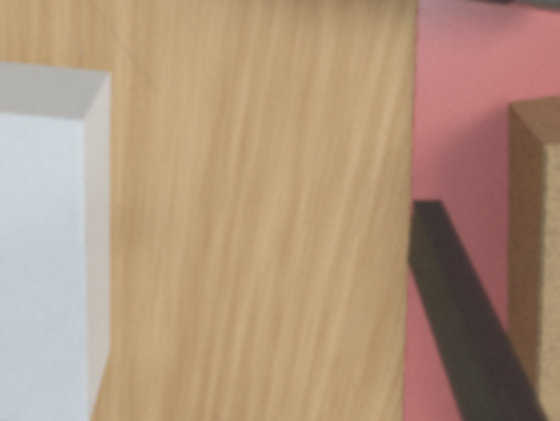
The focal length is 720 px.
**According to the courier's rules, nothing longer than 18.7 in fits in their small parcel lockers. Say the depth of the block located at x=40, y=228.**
6.8 in

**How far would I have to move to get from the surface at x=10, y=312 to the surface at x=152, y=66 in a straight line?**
2.9 in

